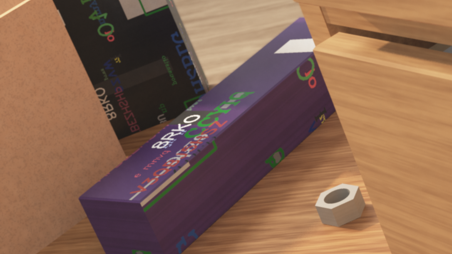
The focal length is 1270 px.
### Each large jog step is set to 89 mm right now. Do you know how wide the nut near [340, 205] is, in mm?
~22 mm

